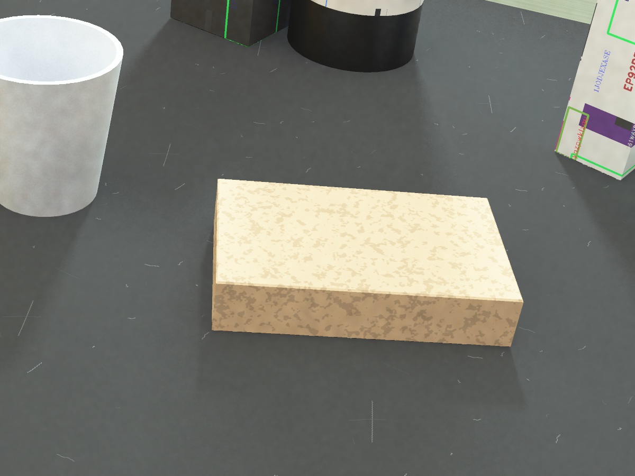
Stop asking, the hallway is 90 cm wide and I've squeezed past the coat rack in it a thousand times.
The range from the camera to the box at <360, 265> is 50 cm.
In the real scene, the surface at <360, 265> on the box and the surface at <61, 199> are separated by 16 cm, point to point.
